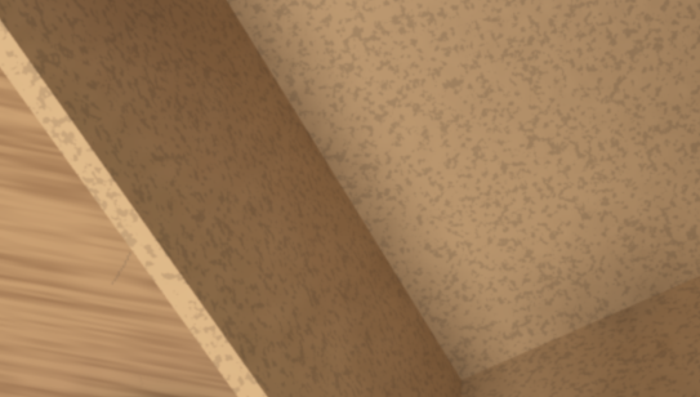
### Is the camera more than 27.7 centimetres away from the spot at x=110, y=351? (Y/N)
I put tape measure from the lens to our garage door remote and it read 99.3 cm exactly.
N.

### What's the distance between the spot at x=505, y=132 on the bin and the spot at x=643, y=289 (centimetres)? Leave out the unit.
5.2

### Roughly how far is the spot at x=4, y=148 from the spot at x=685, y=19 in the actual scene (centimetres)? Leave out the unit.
15.7

